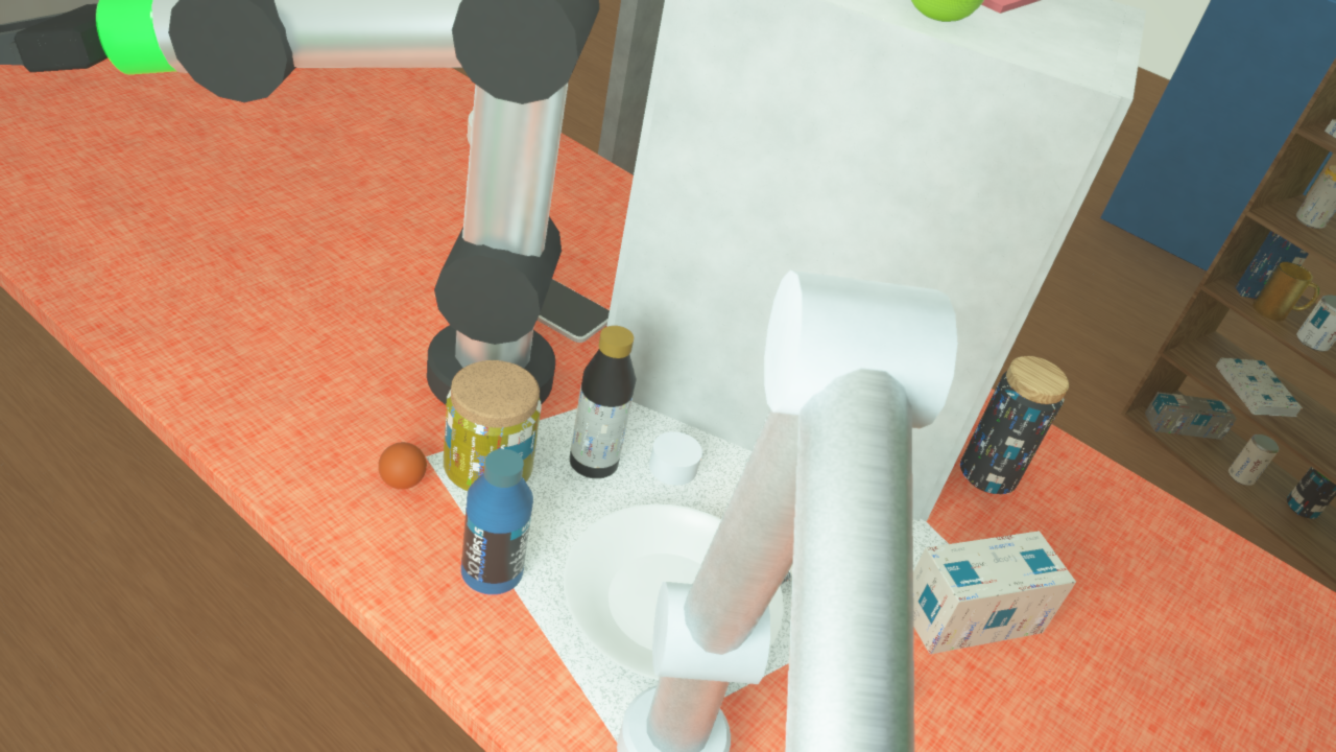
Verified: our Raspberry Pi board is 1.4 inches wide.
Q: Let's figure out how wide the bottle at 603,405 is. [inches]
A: 2 inches
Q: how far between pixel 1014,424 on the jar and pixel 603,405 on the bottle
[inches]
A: 16 inches
